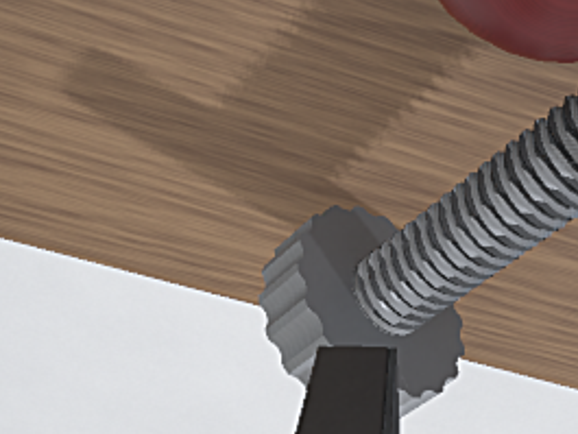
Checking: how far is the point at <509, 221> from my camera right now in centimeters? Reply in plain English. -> The range from the camera to the point at <509, 221> is 13 cm.
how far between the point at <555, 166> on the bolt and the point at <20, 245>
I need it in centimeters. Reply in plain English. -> A straight line from the point at <555, 166> on the bolt to the point at <20, 245> would be 12 cm long.
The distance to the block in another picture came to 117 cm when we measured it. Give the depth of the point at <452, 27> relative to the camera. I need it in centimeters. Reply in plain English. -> In camera coordinates, the point at <452, 27> has a depth of 14 cm.
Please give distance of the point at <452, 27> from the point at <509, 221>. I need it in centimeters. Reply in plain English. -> The point at <452, 27> and the point at <509, 221> are 3 cm apart.
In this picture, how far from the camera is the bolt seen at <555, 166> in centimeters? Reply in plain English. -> The depth of the bolt seen at <555, 166> is 12 cm.
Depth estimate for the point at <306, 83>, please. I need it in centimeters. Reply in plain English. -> The point at <306, 83> is at a depth of 15 cm.
